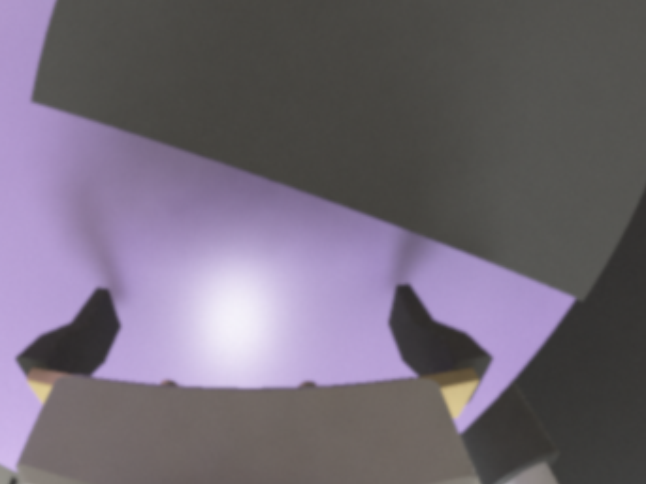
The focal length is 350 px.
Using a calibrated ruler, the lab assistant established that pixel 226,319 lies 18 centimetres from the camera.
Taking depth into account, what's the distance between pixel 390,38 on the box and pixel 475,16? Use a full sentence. A string stretched from pixel 390,38 on the box to pixel 475,16 would measure 3.4 centimetres.
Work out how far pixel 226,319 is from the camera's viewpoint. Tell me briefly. The camera is separated from pixel 226,319 by 18 centimetres.
